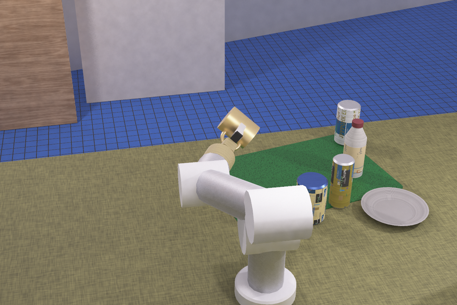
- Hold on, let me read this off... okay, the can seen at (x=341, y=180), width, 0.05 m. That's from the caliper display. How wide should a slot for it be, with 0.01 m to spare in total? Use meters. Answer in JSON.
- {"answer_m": 0.06}
